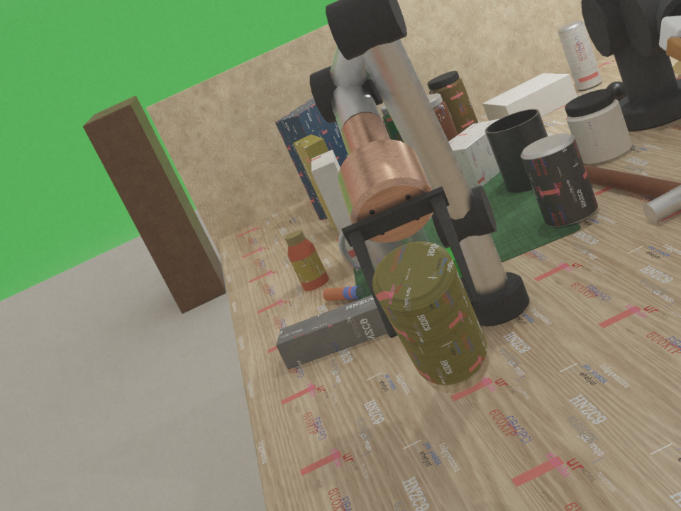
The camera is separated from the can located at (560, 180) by 113.4cm.
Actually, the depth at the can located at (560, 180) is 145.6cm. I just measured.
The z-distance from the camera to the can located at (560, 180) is 145.6cm.
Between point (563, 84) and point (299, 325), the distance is 113.1cm.
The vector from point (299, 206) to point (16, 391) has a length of 322.6cm.
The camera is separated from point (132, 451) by 358.5cm.
